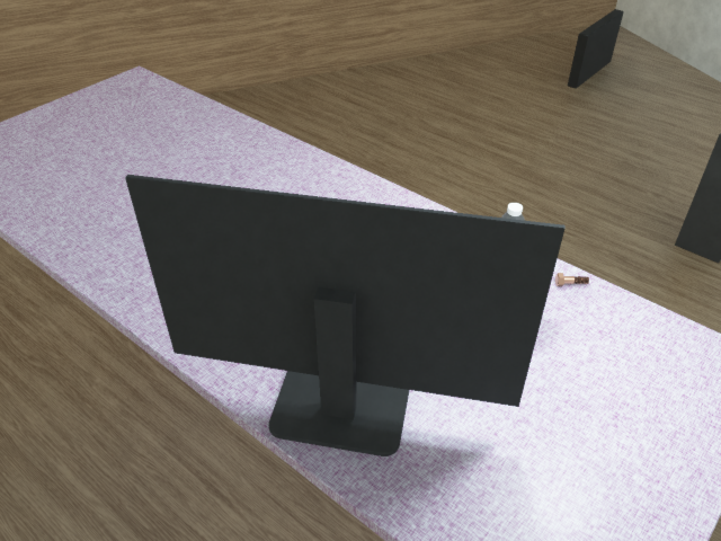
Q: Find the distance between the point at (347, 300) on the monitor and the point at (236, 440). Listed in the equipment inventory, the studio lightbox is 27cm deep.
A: About 109.9cm.
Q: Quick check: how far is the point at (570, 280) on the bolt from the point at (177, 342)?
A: 77.8cm or so.
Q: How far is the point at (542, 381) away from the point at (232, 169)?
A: Estimated: 93.7cm.
